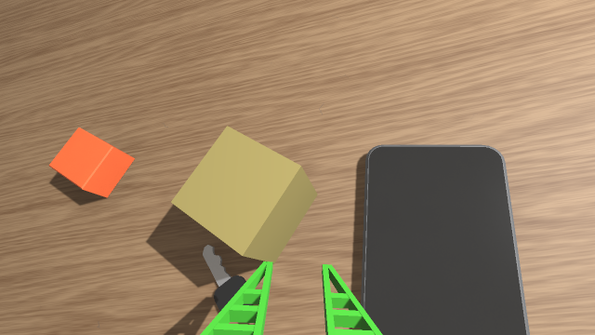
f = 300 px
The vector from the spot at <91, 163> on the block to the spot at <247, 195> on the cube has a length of 0.13 m.
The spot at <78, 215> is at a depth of 0.22 m.
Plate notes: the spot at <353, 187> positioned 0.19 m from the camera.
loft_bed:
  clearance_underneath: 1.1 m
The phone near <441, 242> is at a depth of 0.16 m.
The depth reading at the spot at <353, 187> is 0.19 m.
